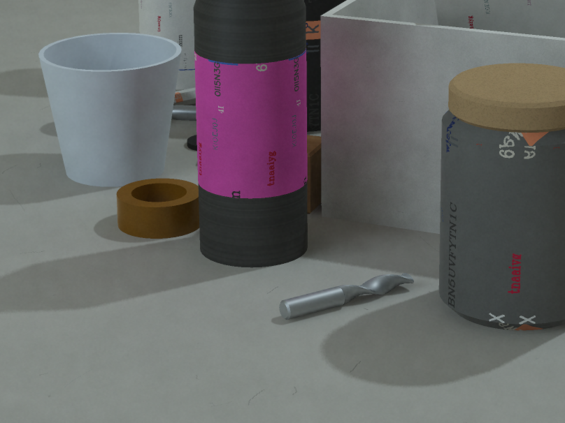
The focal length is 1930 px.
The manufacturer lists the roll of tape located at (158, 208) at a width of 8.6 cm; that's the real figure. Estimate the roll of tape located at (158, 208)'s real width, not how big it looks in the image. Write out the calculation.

Physical size ≈ 8.6 cm (your figure)
There's nothing to calculate: the width is 8.6 cm.
